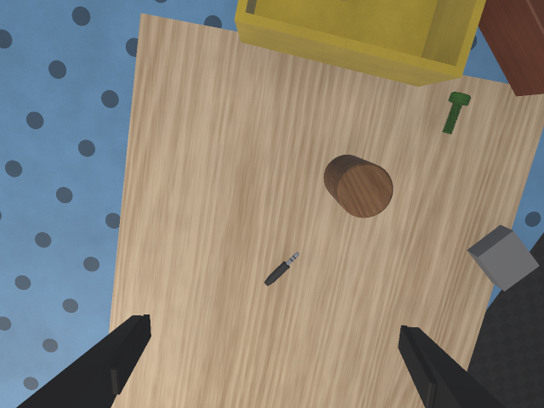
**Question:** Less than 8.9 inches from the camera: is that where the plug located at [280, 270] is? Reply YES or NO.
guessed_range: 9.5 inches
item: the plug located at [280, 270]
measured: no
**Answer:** NO

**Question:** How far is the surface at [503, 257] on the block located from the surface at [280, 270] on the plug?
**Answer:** 7.3 inches

